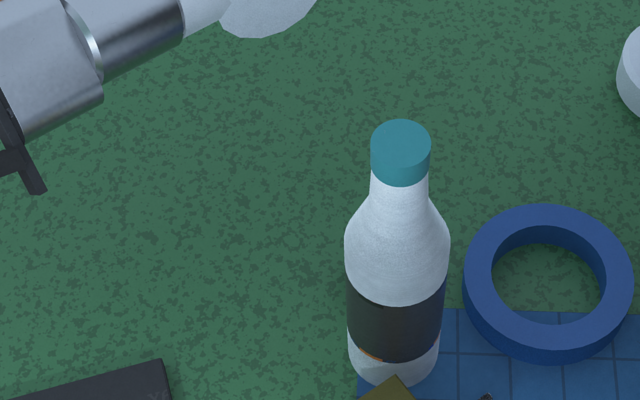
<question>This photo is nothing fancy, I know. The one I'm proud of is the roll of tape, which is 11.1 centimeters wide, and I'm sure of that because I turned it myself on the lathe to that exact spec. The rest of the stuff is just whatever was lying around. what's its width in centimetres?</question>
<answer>11.1 centimeters.</answer>
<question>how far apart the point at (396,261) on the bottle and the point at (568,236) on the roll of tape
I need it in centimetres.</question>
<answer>Approx. 21 centimeters.</answer>
